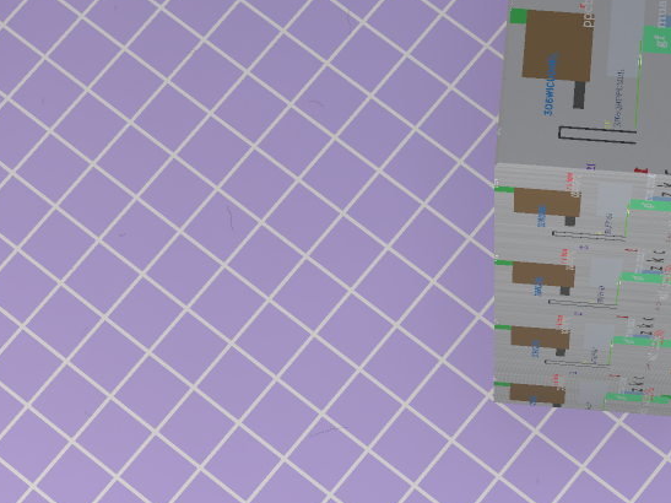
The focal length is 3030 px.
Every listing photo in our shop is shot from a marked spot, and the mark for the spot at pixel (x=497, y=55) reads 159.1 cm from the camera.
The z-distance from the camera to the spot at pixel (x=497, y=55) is 159.1 cm.
